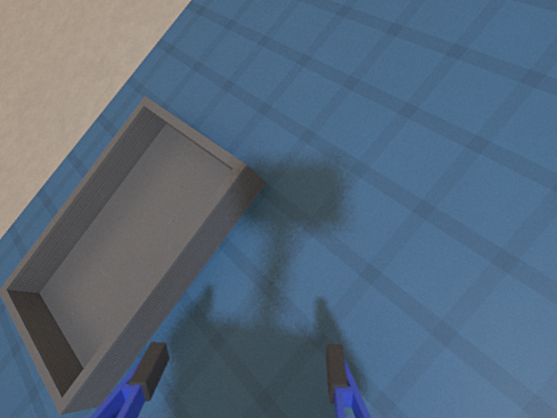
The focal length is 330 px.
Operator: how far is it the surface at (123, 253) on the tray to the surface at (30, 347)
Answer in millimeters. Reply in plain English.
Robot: The direct distance between the surface at (123, 253) on the tray and the surface at (30, 347) works out to 91 mm.
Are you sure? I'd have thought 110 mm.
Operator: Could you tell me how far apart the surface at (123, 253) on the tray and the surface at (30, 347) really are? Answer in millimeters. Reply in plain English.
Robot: In the real scene, the surface at (123, 253) on the tray and the surface at (30, 347) are separated by 91 mm, point to point.
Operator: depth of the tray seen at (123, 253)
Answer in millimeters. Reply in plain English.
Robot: In camera coordinates, the tray seen at (123, 253) has a depth of 279 mm.
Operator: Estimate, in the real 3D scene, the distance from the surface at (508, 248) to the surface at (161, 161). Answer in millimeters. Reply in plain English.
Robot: Going straight from the surface at (508, 248) to the surface at (161, 161) covers 265 mm.
